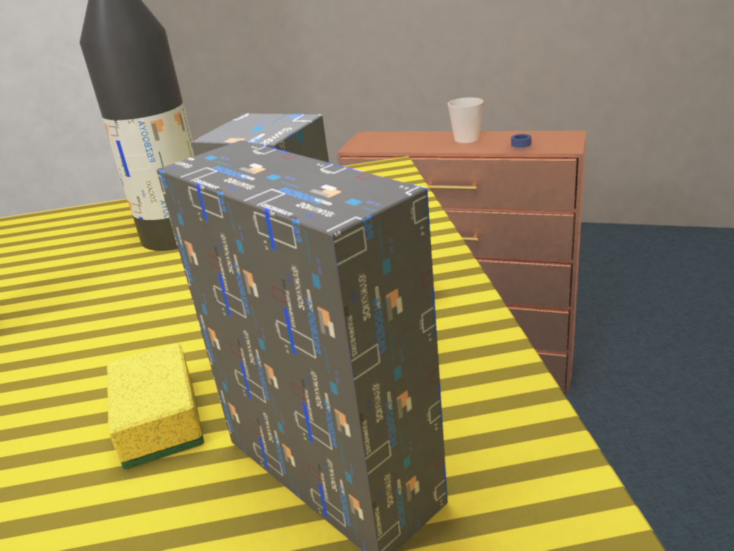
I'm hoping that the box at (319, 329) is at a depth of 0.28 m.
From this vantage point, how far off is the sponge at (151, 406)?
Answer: Somewhere near 0.448 m.
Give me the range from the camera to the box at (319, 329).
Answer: Roughly 0.301 m from the viewpoint.
